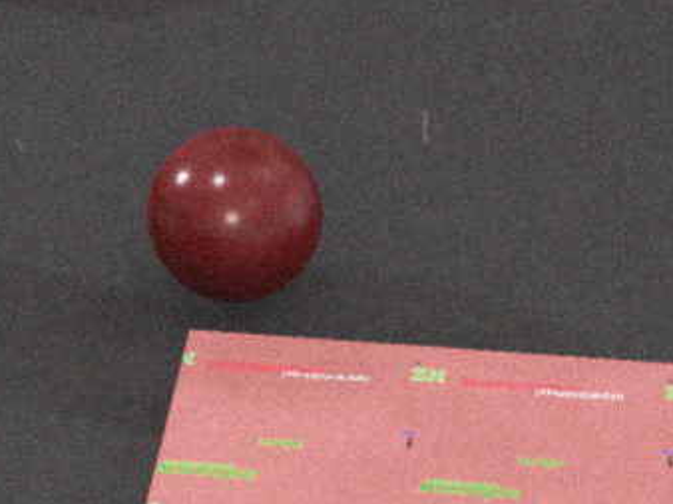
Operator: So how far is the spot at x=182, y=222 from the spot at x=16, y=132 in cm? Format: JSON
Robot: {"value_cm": 13.8}
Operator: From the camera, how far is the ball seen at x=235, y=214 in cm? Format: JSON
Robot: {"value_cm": 122.2}
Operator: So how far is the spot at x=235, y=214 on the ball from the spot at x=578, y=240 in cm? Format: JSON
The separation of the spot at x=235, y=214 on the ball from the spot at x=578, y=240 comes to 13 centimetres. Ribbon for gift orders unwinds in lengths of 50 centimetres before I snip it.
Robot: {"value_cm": 13}
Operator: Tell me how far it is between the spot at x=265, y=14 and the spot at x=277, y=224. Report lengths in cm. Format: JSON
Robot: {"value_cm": 20.1}
